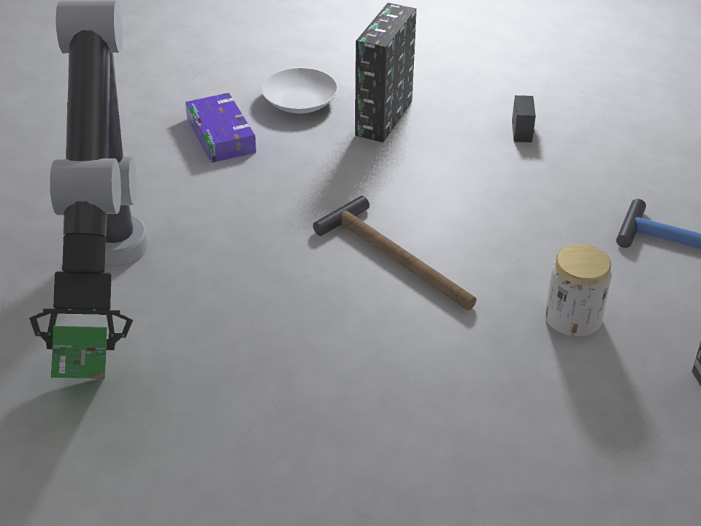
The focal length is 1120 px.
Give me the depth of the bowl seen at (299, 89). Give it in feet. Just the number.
7.5
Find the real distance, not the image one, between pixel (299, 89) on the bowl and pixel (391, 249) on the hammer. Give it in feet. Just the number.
1.8
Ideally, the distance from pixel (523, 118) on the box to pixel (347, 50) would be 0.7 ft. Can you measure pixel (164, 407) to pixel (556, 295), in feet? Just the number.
2
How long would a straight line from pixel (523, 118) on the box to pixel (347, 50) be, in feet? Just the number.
1.6
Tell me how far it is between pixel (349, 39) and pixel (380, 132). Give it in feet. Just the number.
1.3
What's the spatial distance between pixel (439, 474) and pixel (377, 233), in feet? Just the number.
1.6
